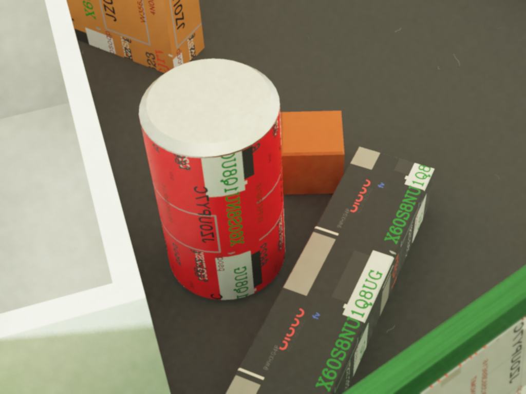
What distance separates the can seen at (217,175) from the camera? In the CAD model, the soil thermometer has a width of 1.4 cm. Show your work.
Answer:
Physical span ≈ 6.3 cm
Opposite edges: (153, 182), (282, 177)
Span in pixels = √((282 - 153)² + (182 - 177)²) = 129 px
Focal length ≈ 850 px
Depth = focal length · physical span / span in pixels = 850 · 6.3 / 129 = 41.5 cm
